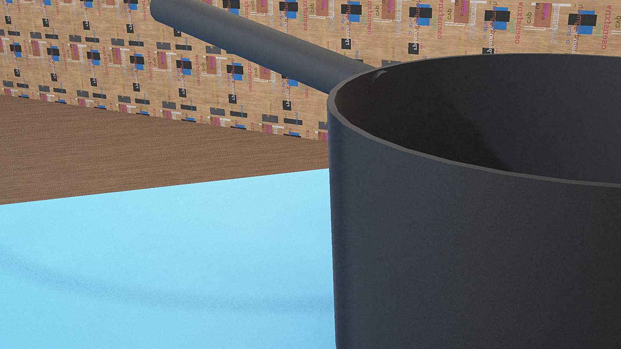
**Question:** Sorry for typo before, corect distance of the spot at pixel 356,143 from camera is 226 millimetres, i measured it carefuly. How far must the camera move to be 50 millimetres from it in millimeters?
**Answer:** 176 millimetres

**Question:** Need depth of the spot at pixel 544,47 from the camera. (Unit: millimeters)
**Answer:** 2331 millimetres

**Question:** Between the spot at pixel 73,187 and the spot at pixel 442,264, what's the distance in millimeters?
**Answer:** 2373 millimetres

